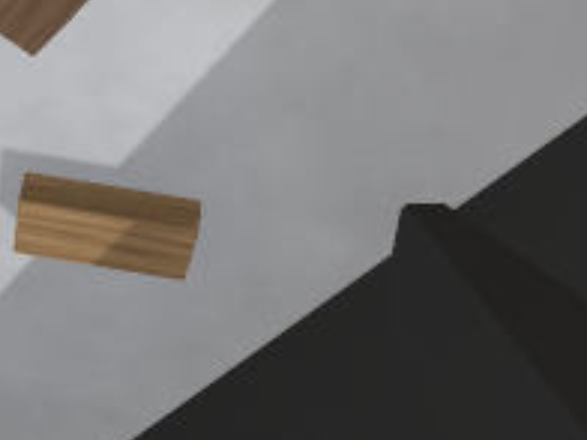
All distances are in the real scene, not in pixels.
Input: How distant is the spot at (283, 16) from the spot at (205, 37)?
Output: 30 mm
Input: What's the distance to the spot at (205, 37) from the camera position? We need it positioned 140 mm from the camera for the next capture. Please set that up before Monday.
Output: 357 mm
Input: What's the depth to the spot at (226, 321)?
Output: 488 mm
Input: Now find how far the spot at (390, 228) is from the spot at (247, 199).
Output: 66 mm
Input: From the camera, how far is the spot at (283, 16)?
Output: 353 mm
